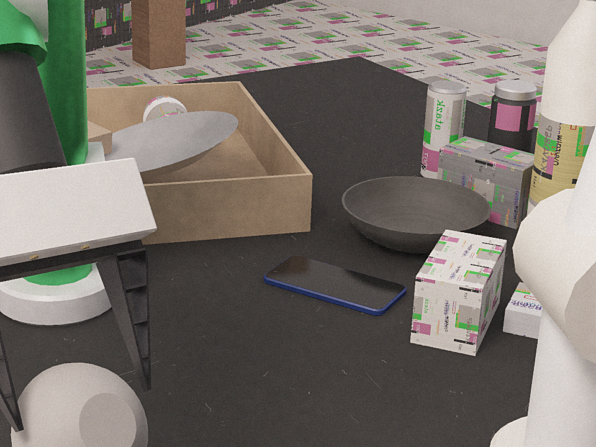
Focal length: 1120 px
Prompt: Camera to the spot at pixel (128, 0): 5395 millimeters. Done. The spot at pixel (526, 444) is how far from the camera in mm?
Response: 1083 millimeters.

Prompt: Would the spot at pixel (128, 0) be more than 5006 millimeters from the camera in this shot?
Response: Yes.

